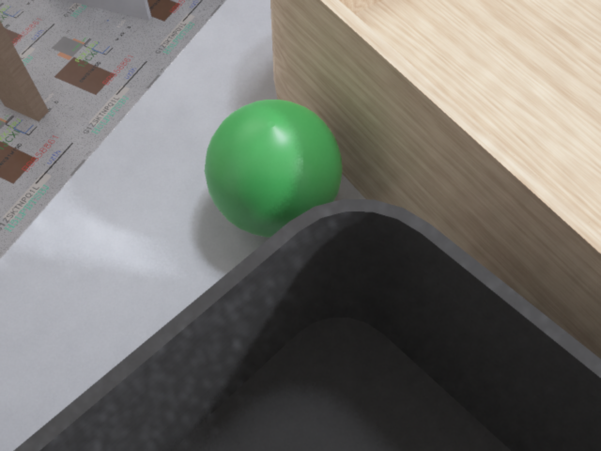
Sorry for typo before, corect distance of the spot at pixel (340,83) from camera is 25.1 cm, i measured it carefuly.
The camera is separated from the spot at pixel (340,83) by 25.1 cm.
